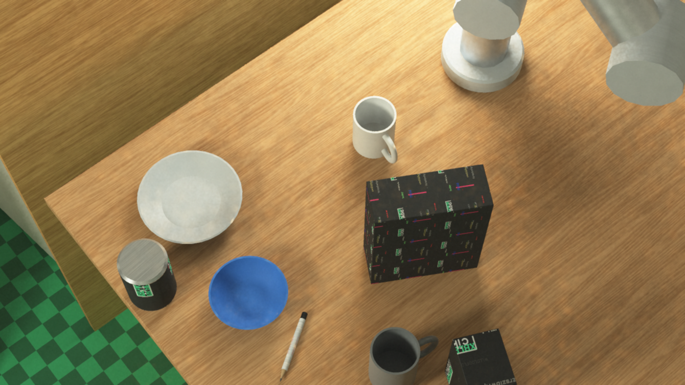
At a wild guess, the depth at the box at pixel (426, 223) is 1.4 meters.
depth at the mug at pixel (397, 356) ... 1.71 meters
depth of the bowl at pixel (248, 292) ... 1.76 meters
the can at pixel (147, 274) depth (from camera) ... 1.66 meters
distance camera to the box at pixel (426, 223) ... 1.61 meters
